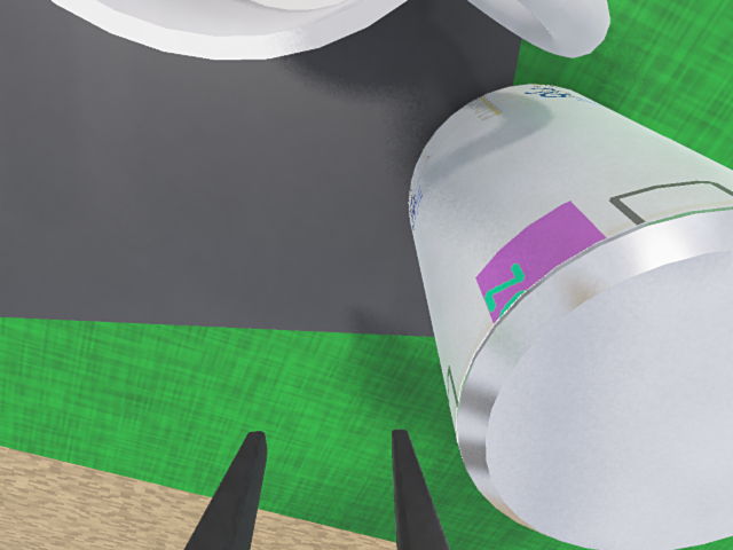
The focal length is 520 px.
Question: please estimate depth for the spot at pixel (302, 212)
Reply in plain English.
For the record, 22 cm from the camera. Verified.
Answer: The z-distance from the camera to the spot at pixel (302, 212) is 22 cm.

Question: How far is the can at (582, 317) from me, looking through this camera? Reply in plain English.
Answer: Measured from the camera, the can at (582, 317) is 8.9 cm away.

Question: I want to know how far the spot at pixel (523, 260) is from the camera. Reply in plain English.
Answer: The spot at pixel (523, 260) has a depth from the camera of 10 cm.

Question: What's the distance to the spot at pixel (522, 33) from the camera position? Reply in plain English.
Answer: The camera is separated from the spot at pixel (522, 33) by 14.5 cm.

